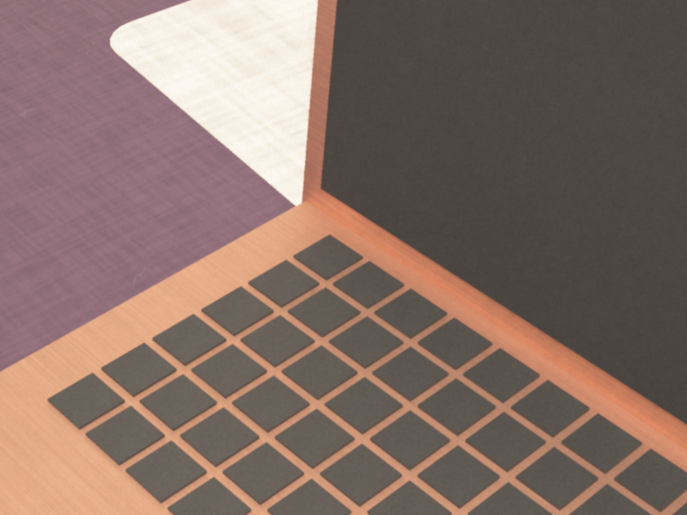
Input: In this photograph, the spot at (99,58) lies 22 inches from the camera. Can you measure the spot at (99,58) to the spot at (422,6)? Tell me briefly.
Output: Straight line: 7.6 inches.
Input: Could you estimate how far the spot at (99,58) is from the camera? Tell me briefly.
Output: 22 inches, as you mentioned.
